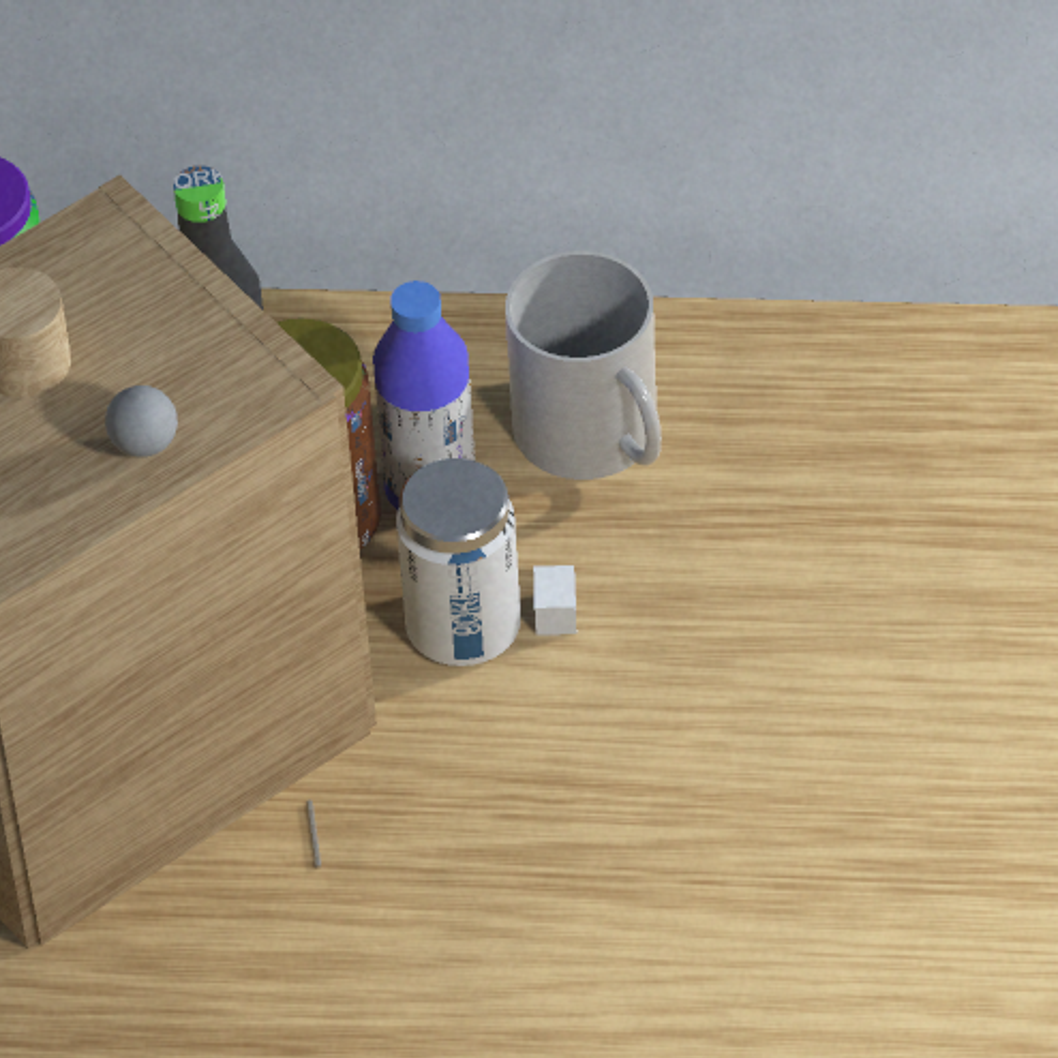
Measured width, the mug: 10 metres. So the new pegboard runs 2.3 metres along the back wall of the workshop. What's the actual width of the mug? 10 metres can't be right. It looks like about 0.09 metres.
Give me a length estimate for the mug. 0.14 metres
